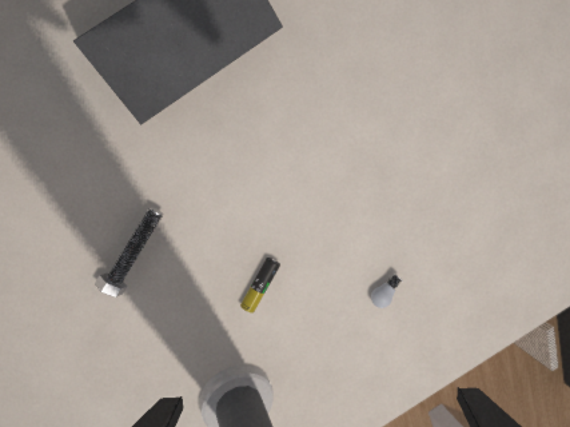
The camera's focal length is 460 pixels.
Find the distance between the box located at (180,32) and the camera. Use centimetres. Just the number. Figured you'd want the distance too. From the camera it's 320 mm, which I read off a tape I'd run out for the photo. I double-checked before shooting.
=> 32
